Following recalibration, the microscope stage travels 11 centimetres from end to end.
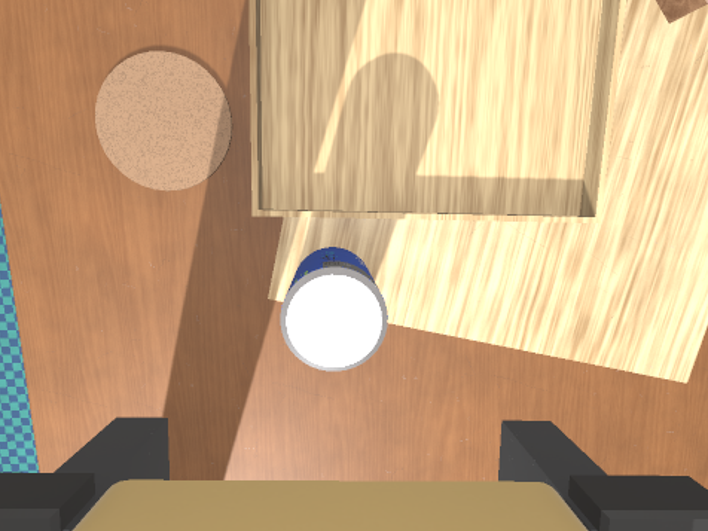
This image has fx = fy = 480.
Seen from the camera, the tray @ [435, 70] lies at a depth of 38.7 centimetres.
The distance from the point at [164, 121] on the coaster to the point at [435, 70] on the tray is 21.7 centimetres.
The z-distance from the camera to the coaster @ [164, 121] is 38.1 centimetres.
